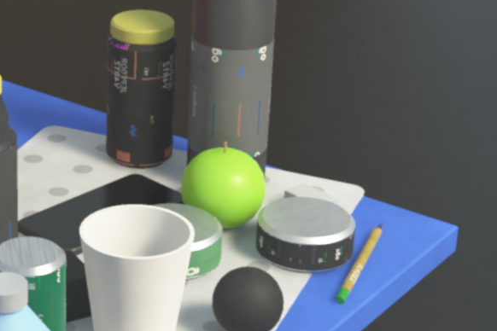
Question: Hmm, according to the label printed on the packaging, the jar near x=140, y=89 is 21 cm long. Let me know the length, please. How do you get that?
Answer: Real size: about 21.0 cm (from the question)
So the length is 21.0 cm.
